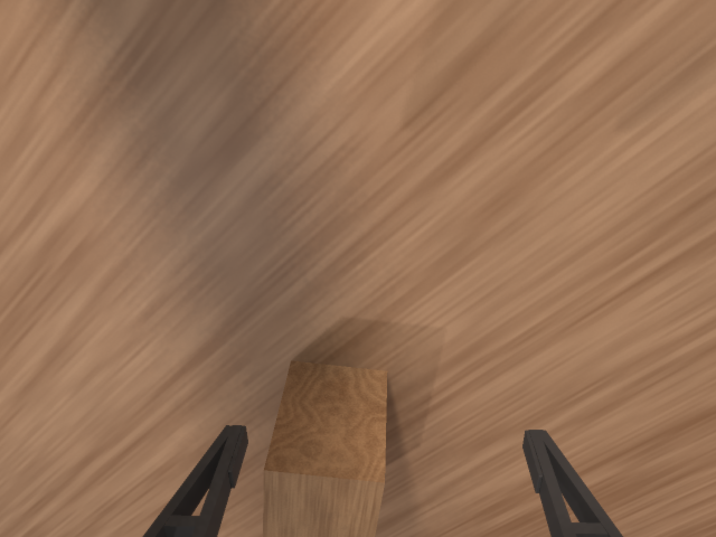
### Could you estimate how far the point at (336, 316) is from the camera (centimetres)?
24.8

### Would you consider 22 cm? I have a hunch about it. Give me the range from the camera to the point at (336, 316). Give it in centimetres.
24.8

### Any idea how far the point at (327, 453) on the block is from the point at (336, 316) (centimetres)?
6

